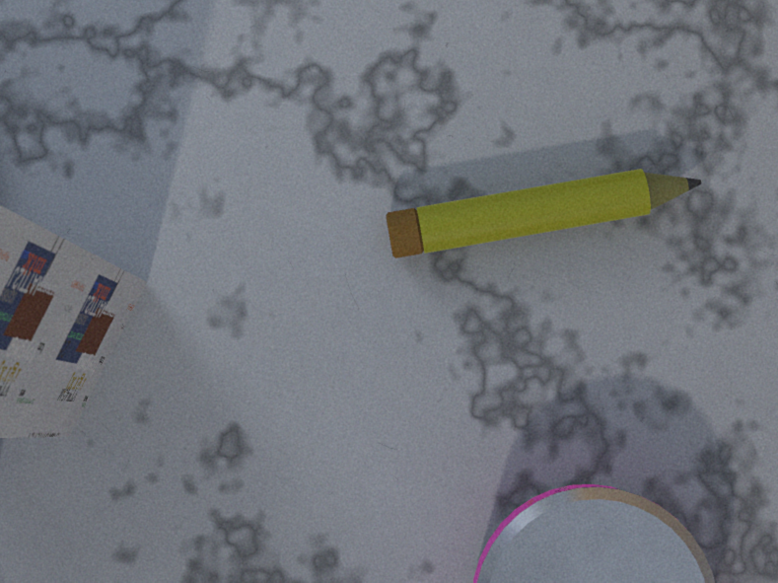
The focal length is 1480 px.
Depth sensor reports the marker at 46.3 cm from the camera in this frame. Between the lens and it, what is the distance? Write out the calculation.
Depth = 46.3 cm (given)
Answer: 46.3 cm
